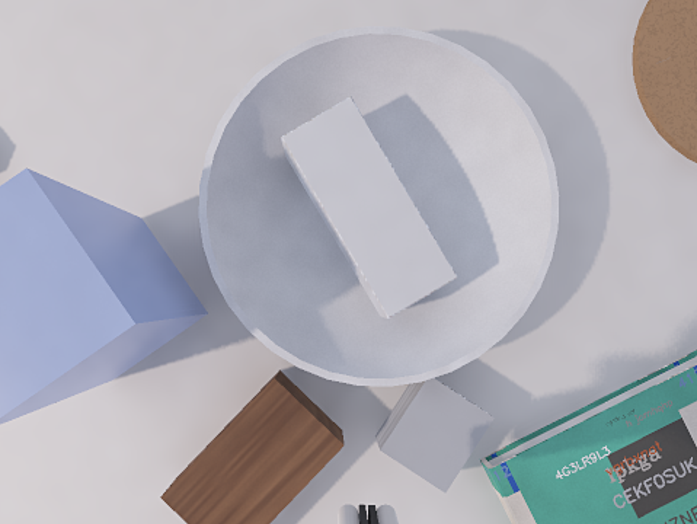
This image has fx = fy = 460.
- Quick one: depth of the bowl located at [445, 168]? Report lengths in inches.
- Measured from the camera, the bowl located at [445, 168] is 8.1in away.
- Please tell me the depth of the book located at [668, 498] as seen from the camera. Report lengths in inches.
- The range from the camera to the book located at [668, 498] is 7.5in.
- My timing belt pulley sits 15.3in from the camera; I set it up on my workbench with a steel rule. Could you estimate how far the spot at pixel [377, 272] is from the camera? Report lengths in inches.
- The distance from the camera to the spot at pixel [377, 272] is 6.8in.
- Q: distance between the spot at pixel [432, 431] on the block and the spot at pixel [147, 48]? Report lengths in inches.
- A straight line from the spot at pixel [432, 431] on the block to the spot at pixel [147, 48] would be 8.1in long.
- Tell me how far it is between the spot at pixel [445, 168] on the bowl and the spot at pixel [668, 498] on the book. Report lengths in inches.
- A straight line from the spot at pixel [445, 168] on the bowl to the spot at pixel [668, 498] on the book would be 6.6in long.
